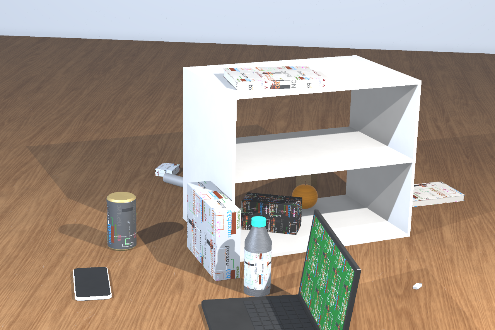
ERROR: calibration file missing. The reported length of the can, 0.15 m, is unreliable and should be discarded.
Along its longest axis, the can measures 0.13 m.
